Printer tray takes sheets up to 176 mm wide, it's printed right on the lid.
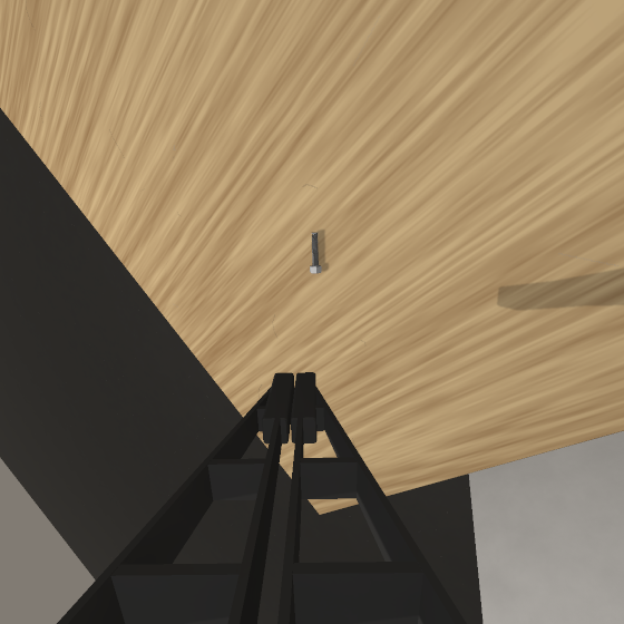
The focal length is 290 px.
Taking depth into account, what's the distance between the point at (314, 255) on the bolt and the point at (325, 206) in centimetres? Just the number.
3.4
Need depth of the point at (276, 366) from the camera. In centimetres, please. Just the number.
25.9
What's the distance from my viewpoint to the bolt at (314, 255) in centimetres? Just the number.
20.7
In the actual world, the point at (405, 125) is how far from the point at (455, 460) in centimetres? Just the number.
23.2
